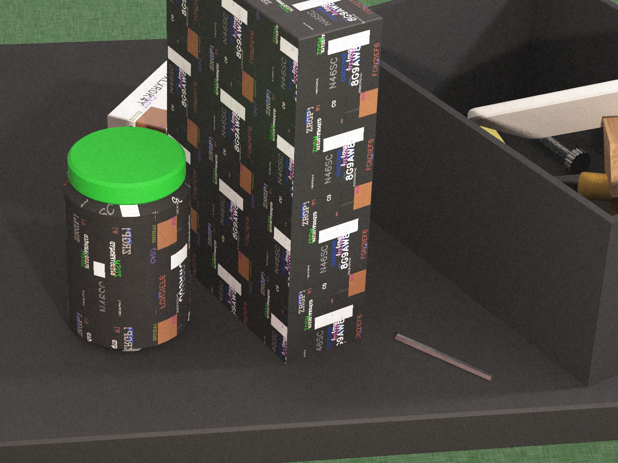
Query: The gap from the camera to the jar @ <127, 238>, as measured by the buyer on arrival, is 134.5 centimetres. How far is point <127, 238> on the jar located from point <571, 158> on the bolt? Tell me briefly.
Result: Straight line: 45.3 centimetres.
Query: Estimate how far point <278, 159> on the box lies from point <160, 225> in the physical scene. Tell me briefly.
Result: I get 9.9 centimetres.
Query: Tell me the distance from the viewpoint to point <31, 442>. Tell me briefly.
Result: The camera is 131.7 centimetres from point <31, 442>.
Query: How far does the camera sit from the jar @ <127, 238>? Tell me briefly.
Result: You said it's 134.5 centimetres.
